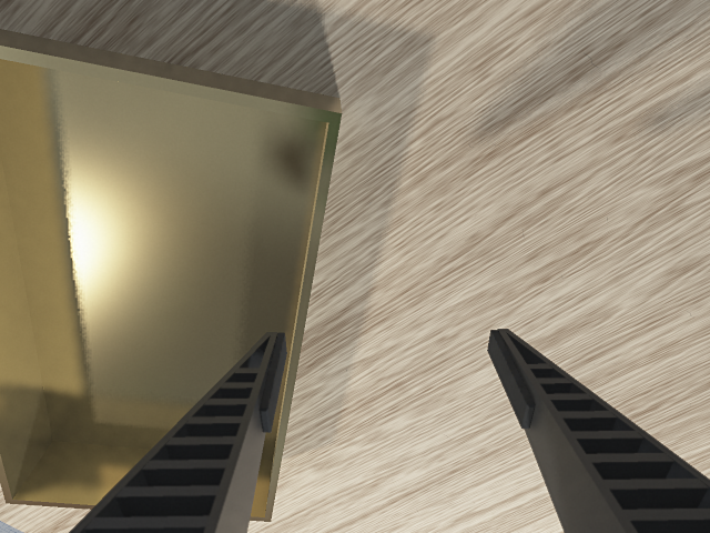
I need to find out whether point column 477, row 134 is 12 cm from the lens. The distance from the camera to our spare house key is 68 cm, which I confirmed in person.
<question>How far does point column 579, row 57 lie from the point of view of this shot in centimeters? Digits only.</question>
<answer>17.5</answer>
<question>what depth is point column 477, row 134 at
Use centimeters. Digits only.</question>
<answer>18.8</answer>
